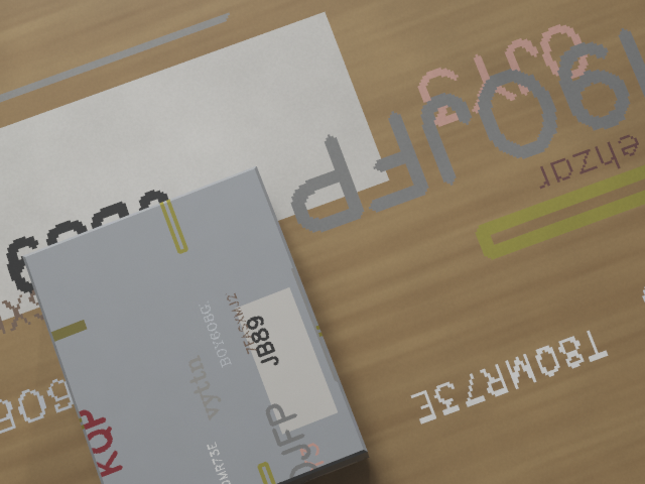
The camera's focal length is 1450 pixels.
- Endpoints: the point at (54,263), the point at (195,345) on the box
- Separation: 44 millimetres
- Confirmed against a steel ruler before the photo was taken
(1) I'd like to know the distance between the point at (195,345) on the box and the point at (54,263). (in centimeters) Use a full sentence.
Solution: Taking depth into account, the point at (195,345) on the box and the point at (54,263) are 4.4 cm apart.
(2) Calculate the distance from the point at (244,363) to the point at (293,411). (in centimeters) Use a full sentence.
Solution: Taking depth into account, the point at (244,363) and the point at (293,411) are 1.8 cm apart.
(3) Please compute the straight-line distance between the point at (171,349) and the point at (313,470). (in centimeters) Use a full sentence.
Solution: Going straight from the point at (171,349) to the point at (313,470) covers 4.9 cm.
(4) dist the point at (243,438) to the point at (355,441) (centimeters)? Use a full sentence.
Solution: The Euclidean distance from the point at (243,438) to the point at (355,441) measures 2.9 cm.
